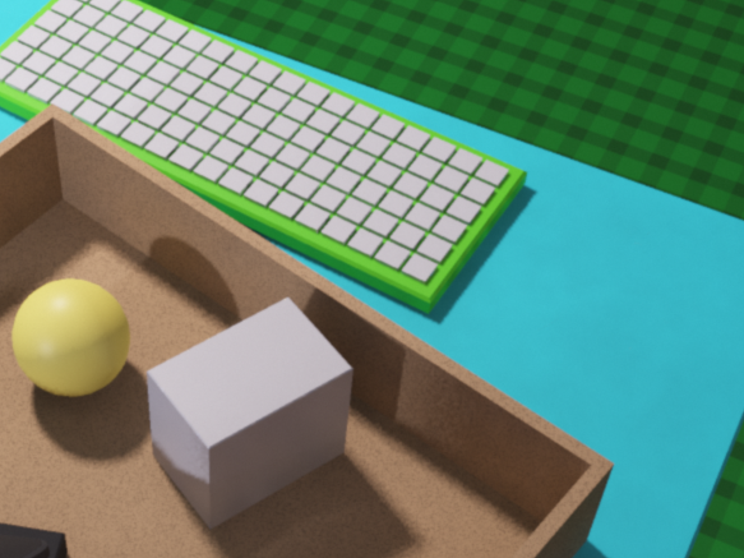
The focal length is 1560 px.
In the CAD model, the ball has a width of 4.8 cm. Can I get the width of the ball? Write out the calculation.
True size ≈ 4.8 cm (as stated)
No estimate is needed, so the answer is 4.8 cm.
